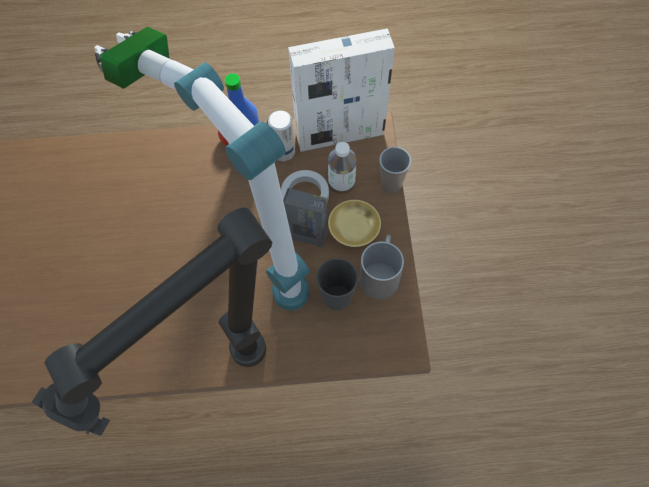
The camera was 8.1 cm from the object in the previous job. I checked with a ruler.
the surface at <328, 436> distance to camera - 196.6 cm
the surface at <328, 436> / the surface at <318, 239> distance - 80.1 cm
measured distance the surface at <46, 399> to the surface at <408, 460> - 121.1 cm
